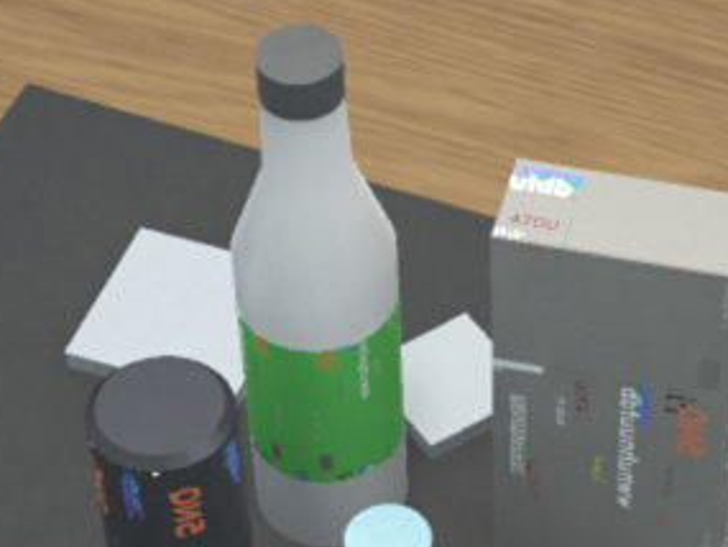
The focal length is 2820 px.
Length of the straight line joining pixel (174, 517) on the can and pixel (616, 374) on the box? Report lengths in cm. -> Approx. 16.4 centimetres
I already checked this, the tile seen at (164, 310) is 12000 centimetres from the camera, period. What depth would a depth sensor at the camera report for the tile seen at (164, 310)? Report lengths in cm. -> Roughly 118 centimetres. The 12000 centimetres figure must have the wrong number or unit.
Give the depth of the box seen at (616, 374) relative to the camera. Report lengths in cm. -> Approx. 99.6 centimetres
